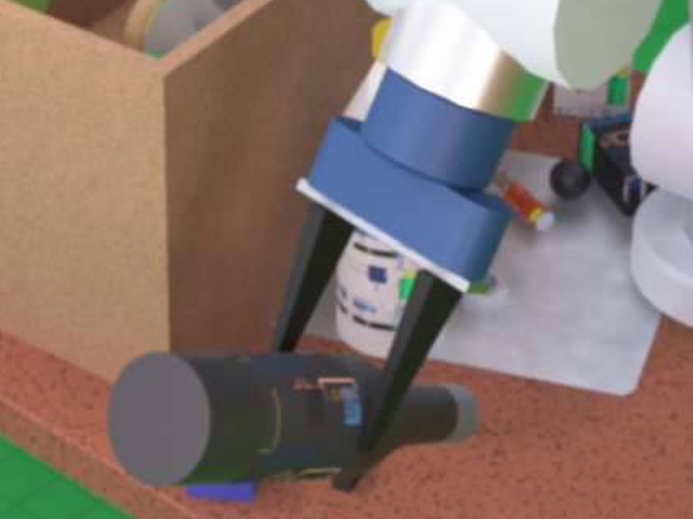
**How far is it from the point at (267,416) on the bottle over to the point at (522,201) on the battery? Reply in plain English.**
Looks like 51 cm.

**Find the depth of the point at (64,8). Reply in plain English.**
It's about 196 cm away.

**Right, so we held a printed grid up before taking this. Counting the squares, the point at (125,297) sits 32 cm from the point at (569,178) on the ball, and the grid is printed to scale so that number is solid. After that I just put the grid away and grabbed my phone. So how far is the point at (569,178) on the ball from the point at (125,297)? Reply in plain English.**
From what you told me, 32 cm.

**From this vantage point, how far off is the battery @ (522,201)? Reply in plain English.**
That's 182 cm.

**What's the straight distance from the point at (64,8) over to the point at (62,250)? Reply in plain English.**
Straight line: 34 cm.

